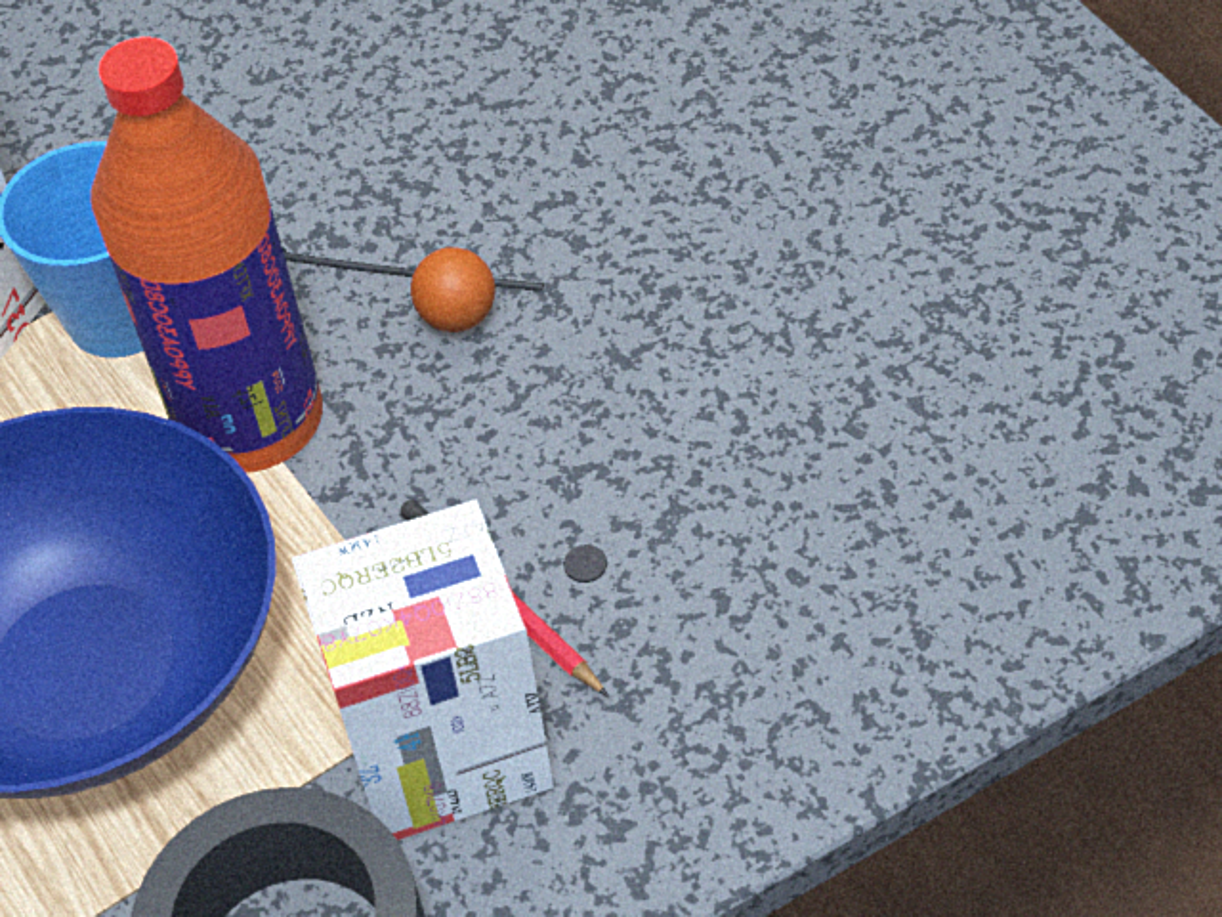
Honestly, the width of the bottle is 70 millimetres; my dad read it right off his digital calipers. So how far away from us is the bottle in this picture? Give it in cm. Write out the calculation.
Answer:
Physical size = 7.0 cm (your figure)
Edges: (118, 281), (276, 228)
Apparent size = √((276 − 118)² + (281 − 228)²) = 167 px
Focal length ≈ 2160 px
Depth = focal length × physical size / apparent size = 2160 × 7.0 / 167 = 90.5 cm
